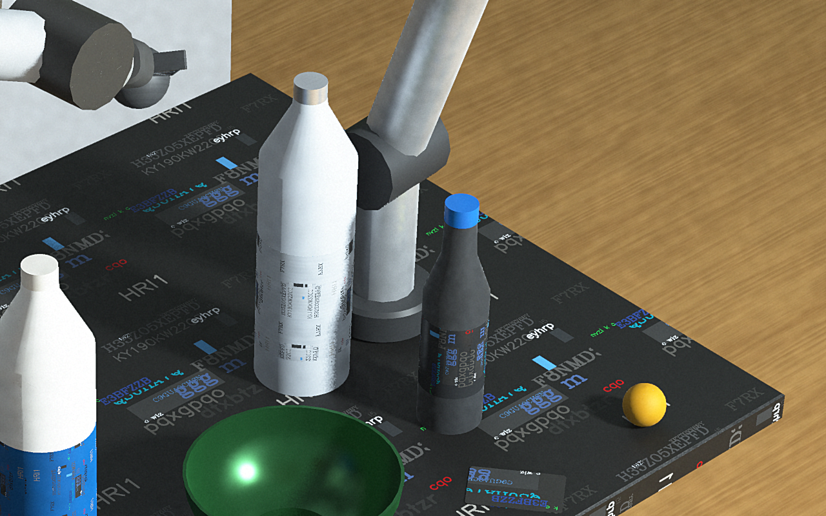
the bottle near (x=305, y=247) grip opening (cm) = 9
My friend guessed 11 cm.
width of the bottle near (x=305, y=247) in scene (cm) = 9
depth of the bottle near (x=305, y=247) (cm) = 310
